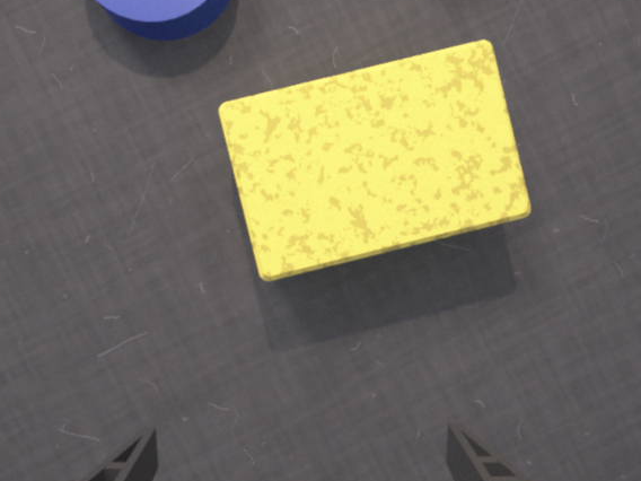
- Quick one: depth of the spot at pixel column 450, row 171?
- 7 inches
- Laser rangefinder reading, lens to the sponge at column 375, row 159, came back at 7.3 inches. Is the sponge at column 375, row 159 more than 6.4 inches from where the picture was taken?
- Yes
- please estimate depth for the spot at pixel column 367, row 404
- 8.8 inches
